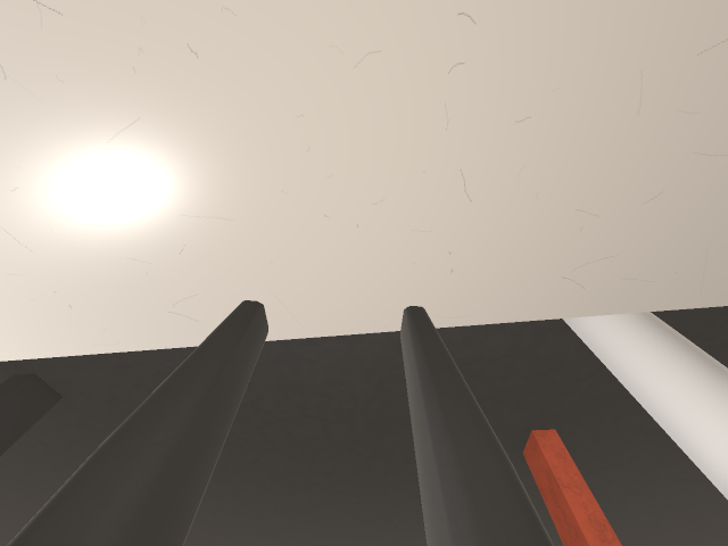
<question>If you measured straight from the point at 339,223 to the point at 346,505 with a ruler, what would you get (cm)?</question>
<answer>283.2 cm</answer>
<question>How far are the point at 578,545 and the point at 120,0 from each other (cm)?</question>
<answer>201.1 cm</answer>
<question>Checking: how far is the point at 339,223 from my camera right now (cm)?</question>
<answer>13 cm</answer>
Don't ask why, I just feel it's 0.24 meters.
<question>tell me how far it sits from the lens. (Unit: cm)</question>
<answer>13 cm</answer>
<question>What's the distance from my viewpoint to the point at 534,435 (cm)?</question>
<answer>149.1 cm</answer>
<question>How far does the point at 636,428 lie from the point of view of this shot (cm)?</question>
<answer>148.6 cm</answer>
